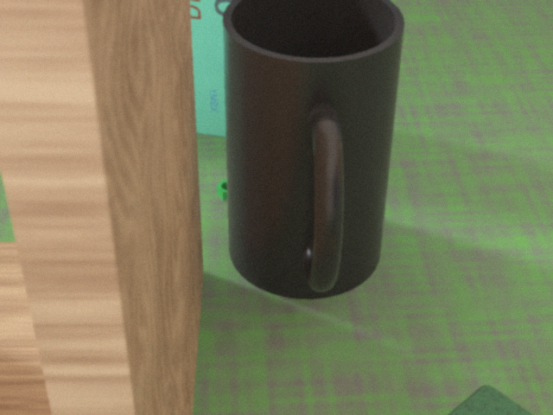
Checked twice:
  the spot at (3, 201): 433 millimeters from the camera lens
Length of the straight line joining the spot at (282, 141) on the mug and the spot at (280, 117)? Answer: It comes to 10 millimeters.
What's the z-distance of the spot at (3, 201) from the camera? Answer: The answer is 433 millimeters.
